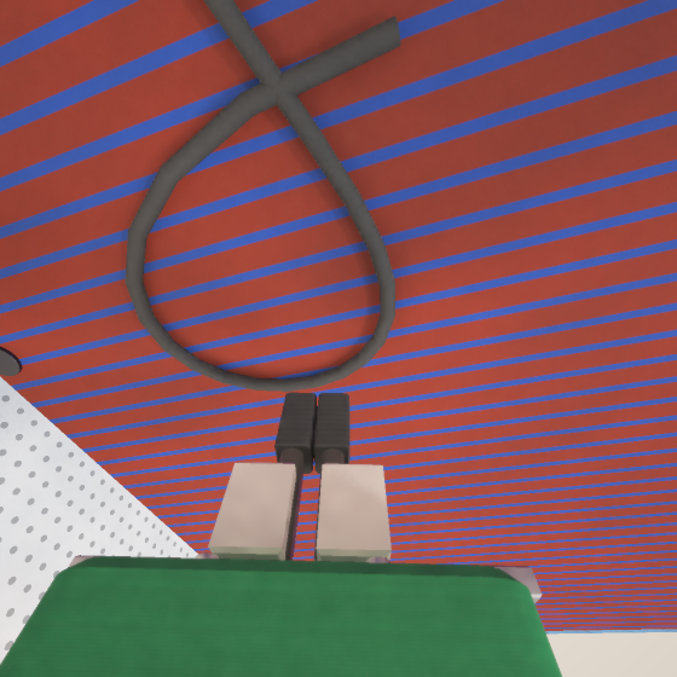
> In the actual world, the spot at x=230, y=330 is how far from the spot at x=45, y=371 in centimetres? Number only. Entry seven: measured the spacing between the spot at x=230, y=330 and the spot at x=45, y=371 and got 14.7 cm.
14.7
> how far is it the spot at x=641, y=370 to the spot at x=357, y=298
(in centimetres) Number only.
18.3
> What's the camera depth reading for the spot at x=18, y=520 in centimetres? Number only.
41.1
